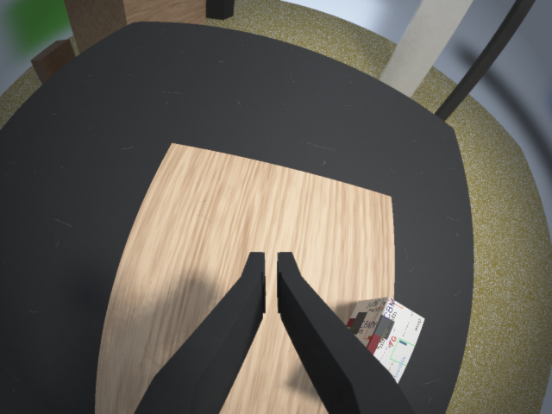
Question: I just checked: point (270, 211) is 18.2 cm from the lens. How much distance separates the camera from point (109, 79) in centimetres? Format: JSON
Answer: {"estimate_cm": 23.3}

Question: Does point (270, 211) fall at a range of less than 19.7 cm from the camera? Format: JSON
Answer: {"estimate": true}

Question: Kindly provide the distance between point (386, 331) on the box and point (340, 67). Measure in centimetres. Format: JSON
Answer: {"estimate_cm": 39}

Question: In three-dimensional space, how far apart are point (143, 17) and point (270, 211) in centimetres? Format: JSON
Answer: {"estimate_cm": 109.8}

